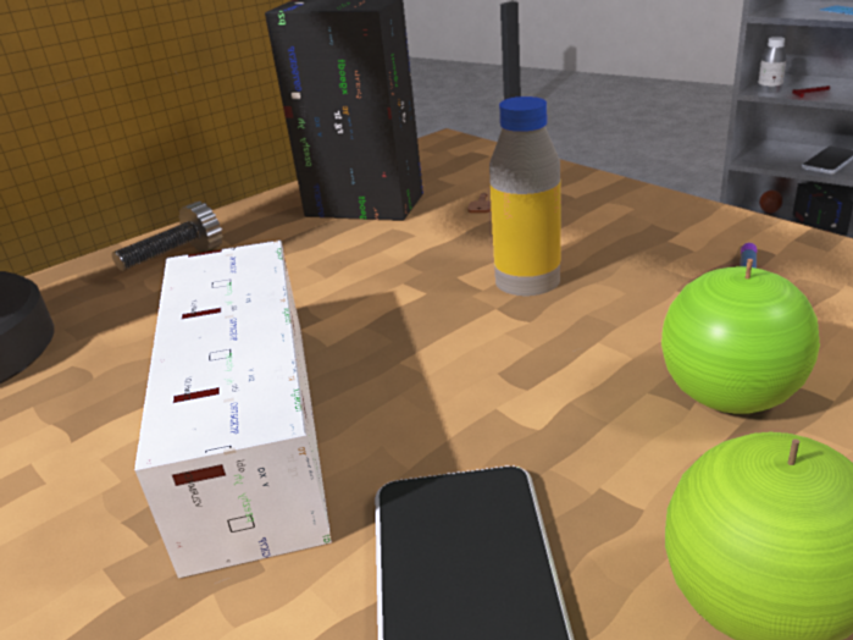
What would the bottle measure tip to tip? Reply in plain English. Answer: Along its longest axis, the bottle measures 5.1 in.
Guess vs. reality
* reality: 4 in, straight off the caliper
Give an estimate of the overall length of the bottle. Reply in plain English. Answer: The true length of the bottle, not its pixel size, is 4 in.
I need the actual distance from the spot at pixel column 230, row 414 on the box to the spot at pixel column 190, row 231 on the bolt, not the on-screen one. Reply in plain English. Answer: The vector from the spot at pixel column 230, row 414 on the box to the spot at pixel column 190, row 231 on the bolt has a length of 10.1 in.
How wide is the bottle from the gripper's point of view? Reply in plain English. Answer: The span of the bottle from edge to edge is 1.4 in.
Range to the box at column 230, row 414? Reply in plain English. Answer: The box at column 230, row 414 is at a depth of 10.6 in.
